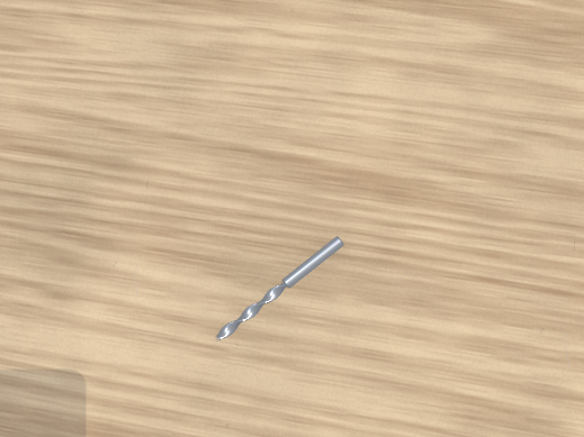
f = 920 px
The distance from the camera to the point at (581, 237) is 32.2 cm.
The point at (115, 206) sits 33.7 cm from the camera.
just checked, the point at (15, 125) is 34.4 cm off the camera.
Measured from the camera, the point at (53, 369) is 33.3 cm away.
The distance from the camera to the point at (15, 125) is 34.4 cm.
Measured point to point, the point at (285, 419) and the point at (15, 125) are 14.8 cm apart.
